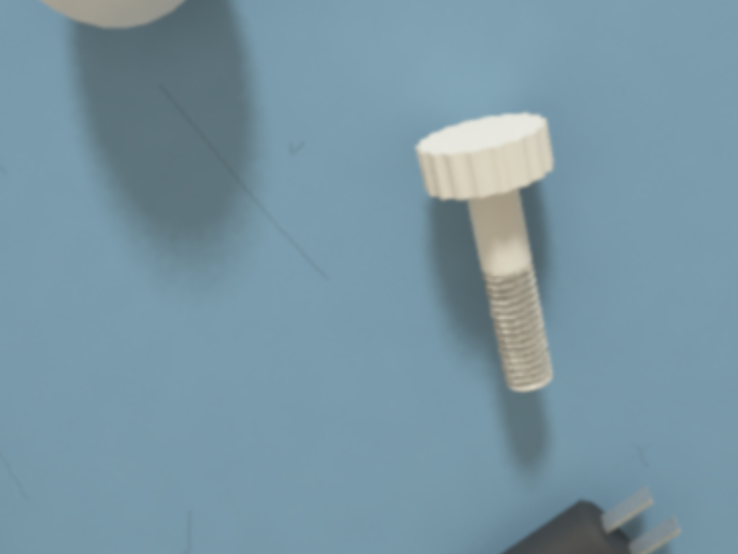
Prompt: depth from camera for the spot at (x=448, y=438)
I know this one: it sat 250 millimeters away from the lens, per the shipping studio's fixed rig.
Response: 250 millimeters

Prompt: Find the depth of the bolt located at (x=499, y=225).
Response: 206 millimeters

